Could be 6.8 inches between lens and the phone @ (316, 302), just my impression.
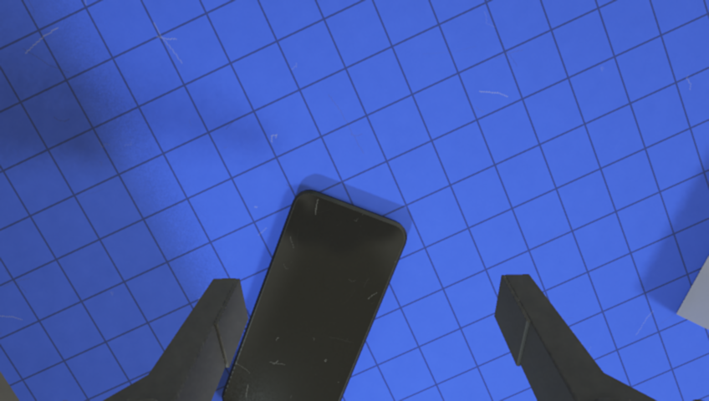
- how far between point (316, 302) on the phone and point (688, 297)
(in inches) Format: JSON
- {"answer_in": 9}
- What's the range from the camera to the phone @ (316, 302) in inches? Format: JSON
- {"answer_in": 8.3}
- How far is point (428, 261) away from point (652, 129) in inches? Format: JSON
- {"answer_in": 5.9}
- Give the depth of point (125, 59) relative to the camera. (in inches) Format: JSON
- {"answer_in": 7.7}
